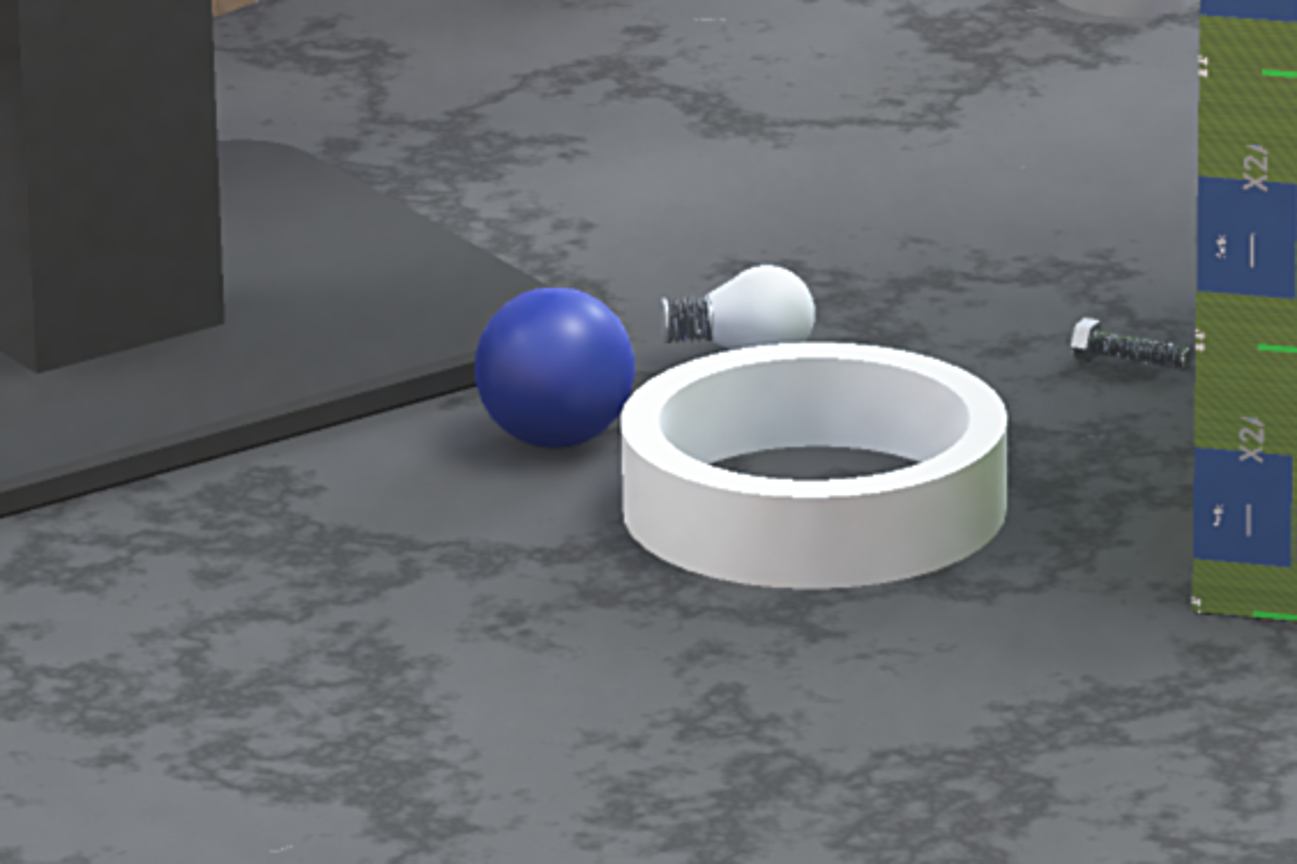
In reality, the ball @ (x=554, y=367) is 0.04 m wide.
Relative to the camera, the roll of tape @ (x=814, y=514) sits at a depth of 1.76 m.
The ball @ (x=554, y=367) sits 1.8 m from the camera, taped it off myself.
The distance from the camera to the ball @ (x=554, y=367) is 1.8 m.
